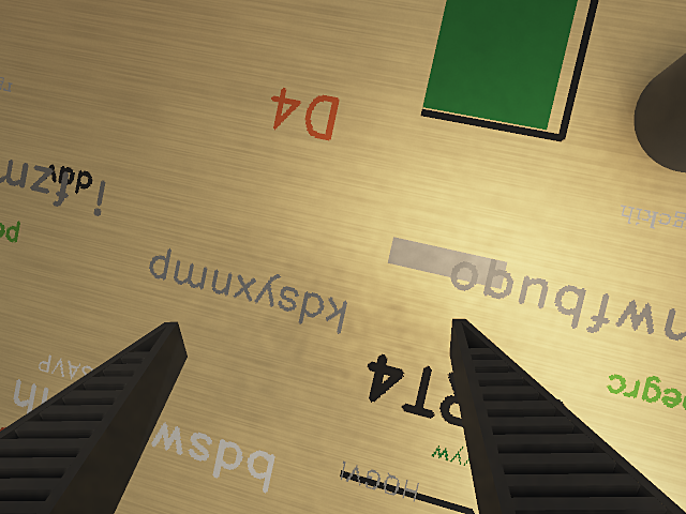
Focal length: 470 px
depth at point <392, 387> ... 19.7 centimeters
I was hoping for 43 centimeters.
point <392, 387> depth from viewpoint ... 19.7 centimeters
